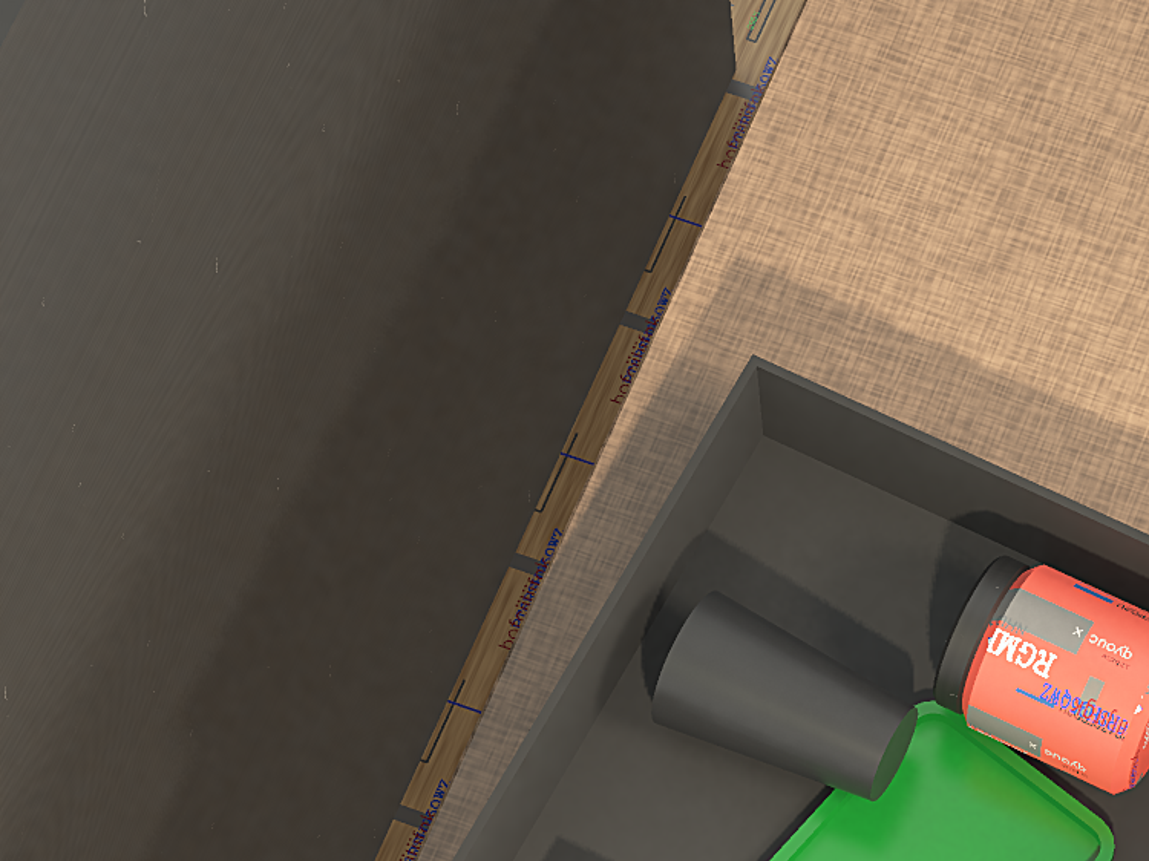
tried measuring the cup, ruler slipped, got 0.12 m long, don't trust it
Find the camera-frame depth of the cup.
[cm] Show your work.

Actual size ≈ 11.5 cm
Edge pixels: (672, 649), (899, 763)
Size in pixels = √((899 - 672)² + (763 - 649)²) = 254 px
Focal length ≈ 5450 px
Depth = focal length × actual size / size in pixels = 5450 × 11.5 / 254 = 246.8 cm
